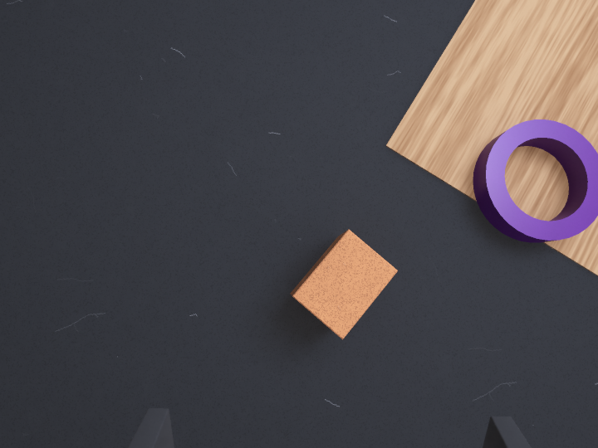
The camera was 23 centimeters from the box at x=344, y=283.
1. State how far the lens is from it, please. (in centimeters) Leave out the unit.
23
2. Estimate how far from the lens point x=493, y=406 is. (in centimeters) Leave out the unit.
26.8
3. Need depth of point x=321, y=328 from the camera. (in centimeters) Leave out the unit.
26.9
